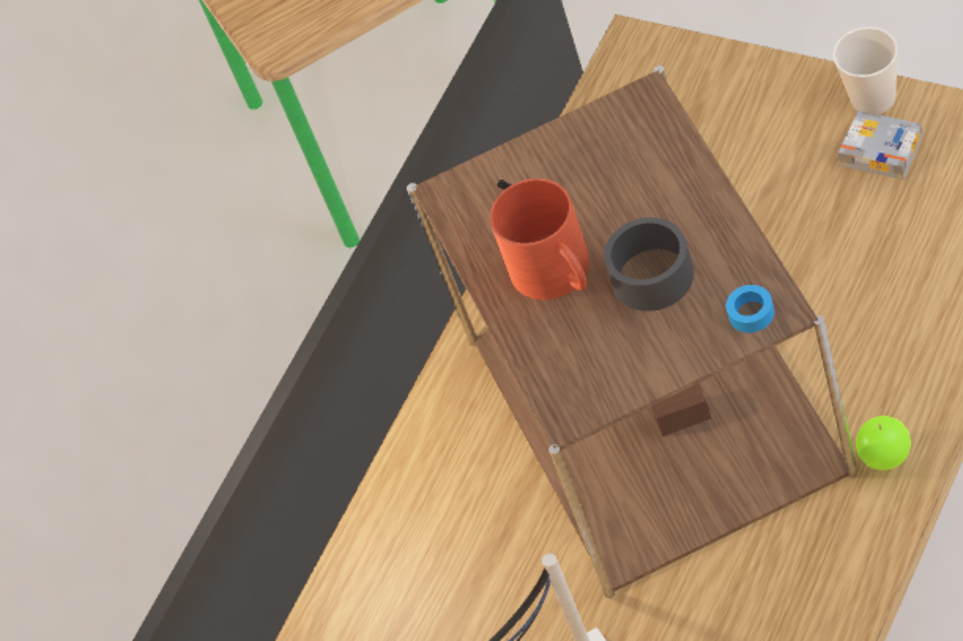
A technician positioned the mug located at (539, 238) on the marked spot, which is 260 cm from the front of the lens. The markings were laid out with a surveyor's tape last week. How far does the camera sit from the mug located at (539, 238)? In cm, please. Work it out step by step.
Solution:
Distance ≈ 260.0 cm (your figure)
There's nothing to calculate: the depth is 260.0 cm.
